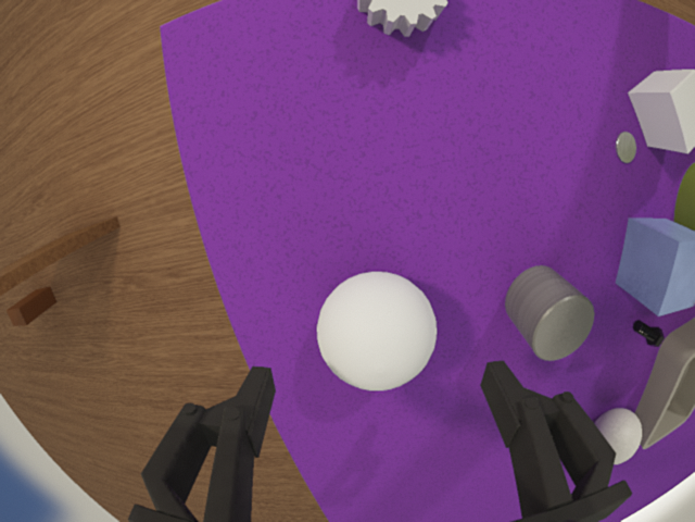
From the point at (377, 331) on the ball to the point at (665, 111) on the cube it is 198 millimetres.
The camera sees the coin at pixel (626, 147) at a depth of 133 millimetres.
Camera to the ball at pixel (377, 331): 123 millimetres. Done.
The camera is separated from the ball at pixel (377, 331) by 123 millimetres.
